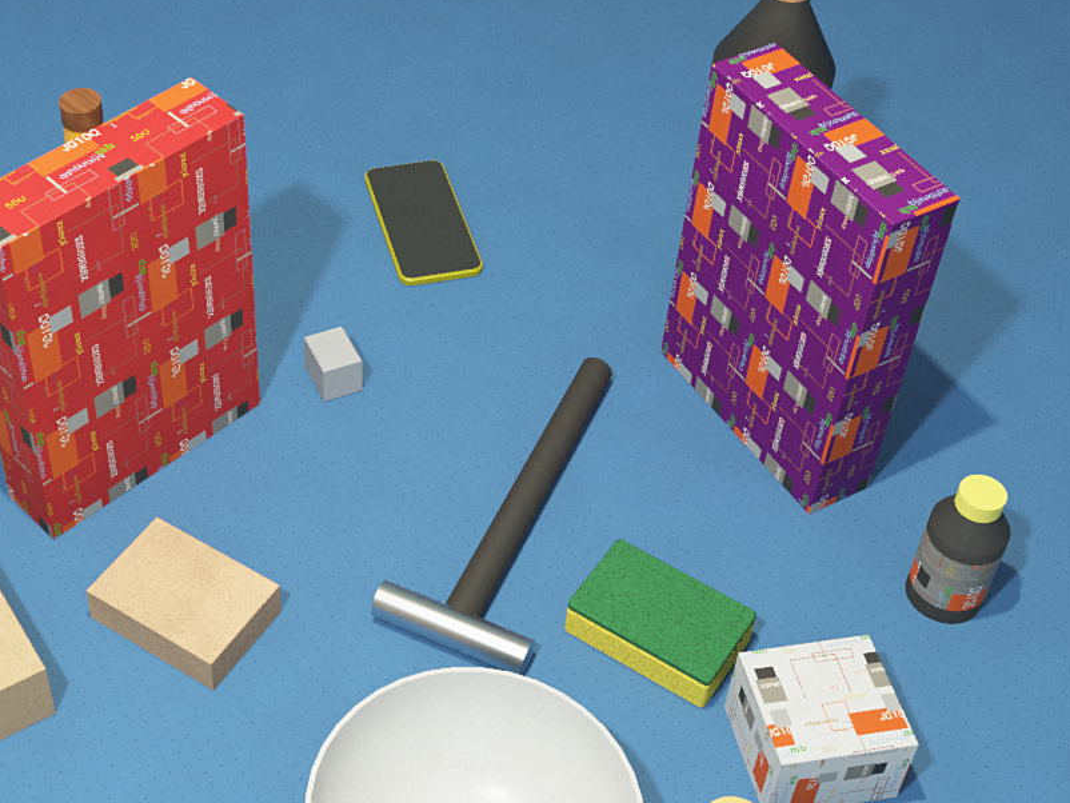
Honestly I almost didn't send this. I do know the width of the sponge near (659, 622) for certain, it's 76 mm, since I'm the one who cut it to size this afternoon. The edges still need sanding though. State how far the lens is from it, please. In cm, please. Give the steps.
Physical size = 7.6 cm (given)
Opposite edges: (632, 667), (686, 573)
Apparent size = √((686 - 632)² + (667 - 573)²) = 108 px
Focal length ≈ 1740 px
Depth = focal length × physical size / apparent size = 1740 × 7.6 / 108 = 122.4 cm
